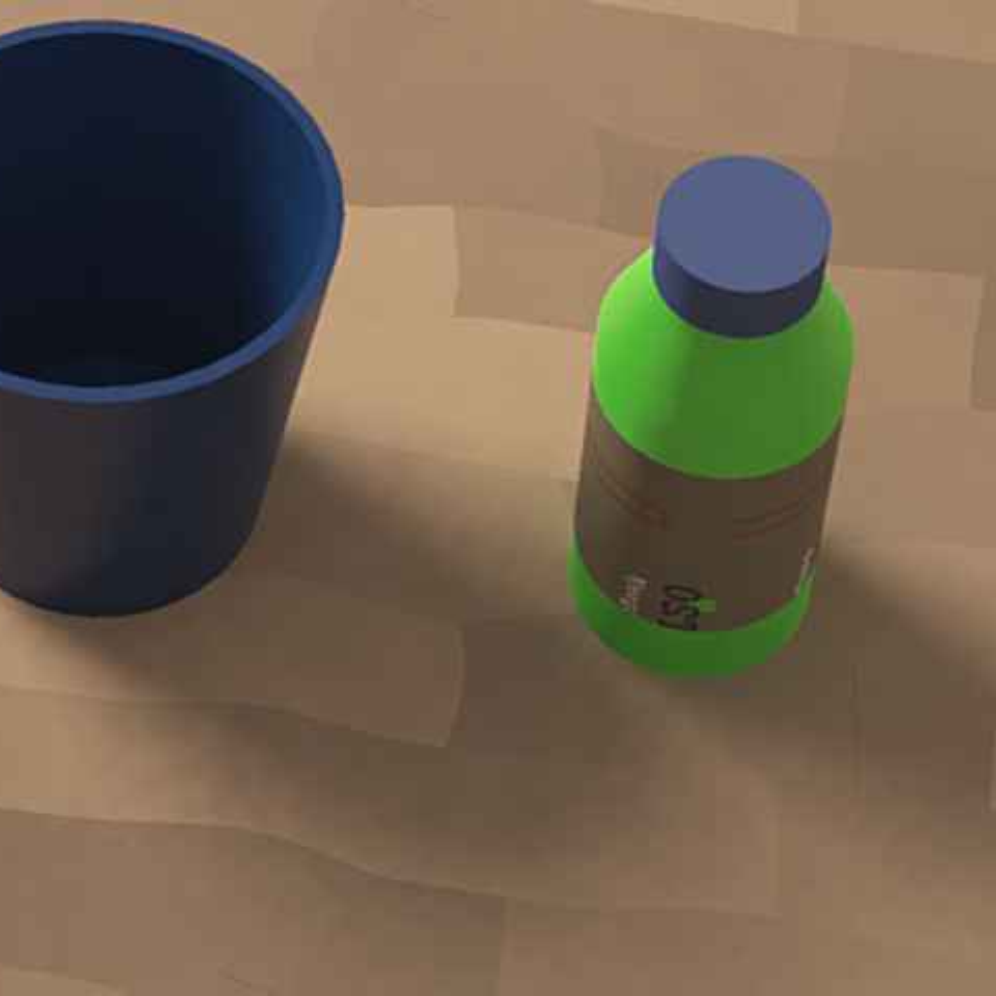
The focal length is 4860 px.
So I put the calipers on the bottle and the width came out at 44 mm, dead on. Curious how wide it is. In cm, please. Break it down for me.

Actual size ~ 4.4 cm (from the question)
No estimate is needed, so the answer is 4.4 cm.
